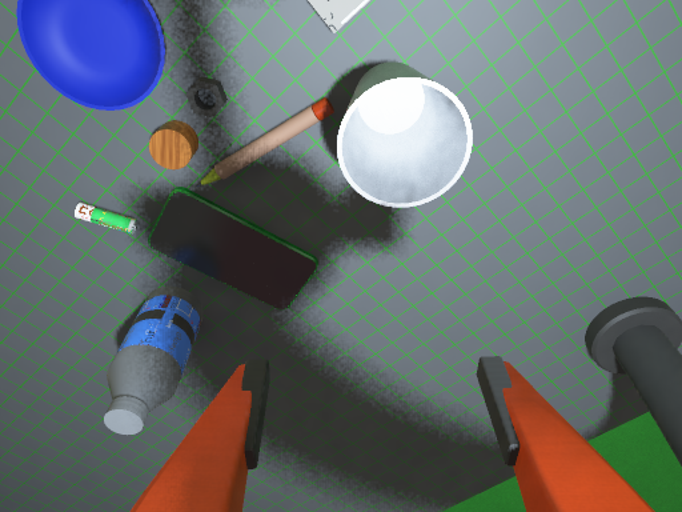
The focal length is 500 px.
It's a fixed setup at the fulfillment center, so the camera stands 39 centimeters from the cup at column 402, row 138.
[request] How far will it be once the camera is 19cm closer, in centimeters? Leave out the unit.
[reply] 20
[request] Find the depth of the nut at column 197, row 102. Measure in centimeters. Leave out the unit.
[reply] 38.3
